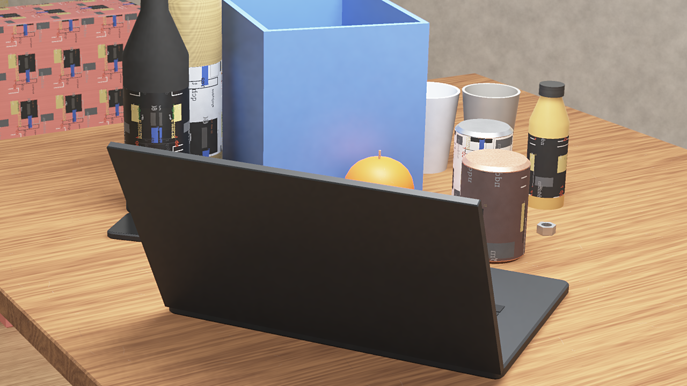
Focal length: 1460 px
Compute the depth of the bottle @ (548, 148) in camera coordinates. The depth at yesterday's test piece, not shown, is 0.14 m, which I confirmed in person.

approximately 1.72 m

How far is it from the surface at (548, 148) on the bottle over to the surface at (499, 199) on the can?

approximately 0.2 m

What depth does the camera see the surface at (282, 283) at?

approximately 1.33 m

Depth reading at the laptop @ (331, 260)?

approximately 1.28 m

